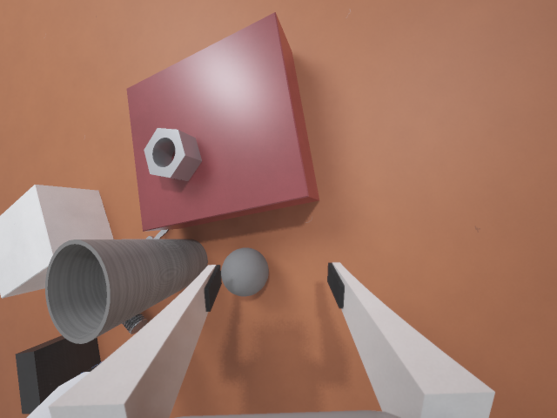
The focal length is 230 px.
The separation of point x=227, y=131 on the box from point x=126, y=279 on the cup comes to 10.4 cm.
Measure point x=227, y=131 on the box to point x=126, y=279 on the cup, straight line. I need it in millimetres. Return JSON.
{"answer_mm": 104}
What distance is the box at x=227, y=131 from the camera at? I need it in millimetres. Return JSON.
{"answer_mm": 147}
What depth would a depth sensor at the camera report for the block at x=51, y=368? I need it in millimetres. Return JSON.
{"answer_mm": 202}
